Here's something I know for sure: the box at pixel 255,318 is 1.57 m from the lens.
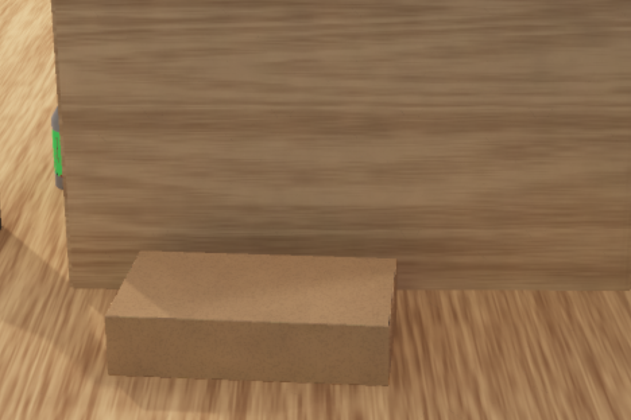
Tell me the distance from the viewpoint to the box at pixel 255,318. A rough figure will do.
1.57 m
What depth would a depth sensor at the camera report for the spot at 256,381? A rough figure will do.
1.59 m
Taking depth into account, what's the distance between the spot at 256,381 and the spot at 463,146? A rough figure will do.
0.38 m
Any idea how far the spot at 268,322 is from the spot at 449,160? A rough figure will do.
0.32 m
